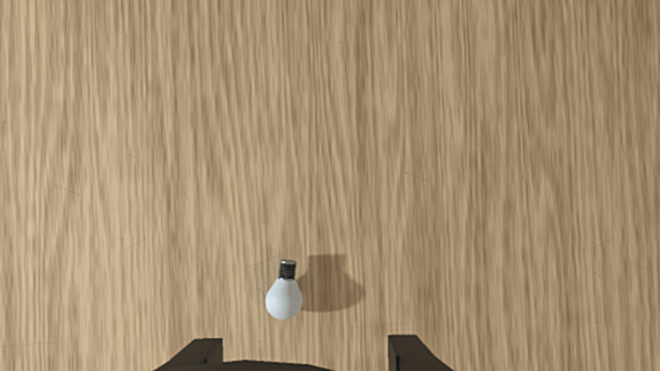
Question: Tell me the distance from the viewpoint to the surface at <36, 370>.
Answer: 27 cm.

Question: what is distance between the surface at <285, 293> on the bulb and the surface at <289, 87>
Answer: 14.2 cm.

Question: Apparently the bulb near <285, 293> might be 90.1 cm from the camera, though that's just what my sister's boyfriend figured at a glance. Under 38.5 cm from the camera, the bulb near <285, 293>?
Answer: Yes.

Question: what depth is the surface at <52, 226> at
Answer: 27.3 cm.

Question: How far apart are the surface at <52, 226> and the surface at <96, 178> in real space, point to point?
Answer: 4.4 cm.

